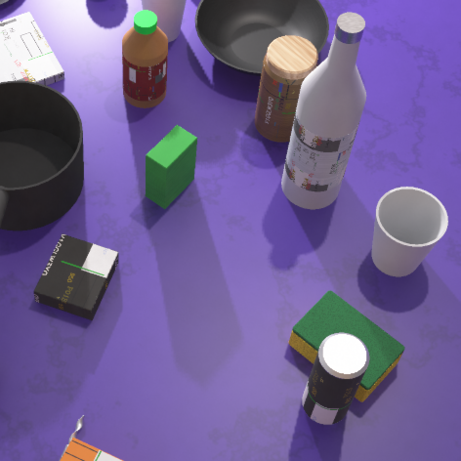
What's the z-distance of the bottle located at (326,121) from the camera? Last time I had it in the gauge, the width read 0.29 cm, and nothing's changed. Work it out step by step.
0.29 cm can't be right, so I'll go by the picture.
True size ≈ 7.4 cm
Edges: (297, 101), (359, 119)
Size in the image = √((359 - 297)² + (119 - 101)²) = 65 px
Focal length ≈ 1020 px
Depth = focal length · true size / size in the image = 1020 · 7.4 / 65 = 116.1 cm
